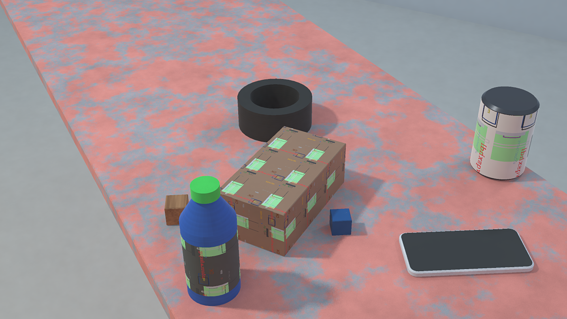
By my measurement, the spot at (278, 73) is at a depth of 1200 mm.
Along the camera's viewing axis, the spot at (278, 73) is 1200 mm out.
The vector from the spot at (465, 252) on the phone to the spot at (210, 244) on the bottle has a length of 310 mm.
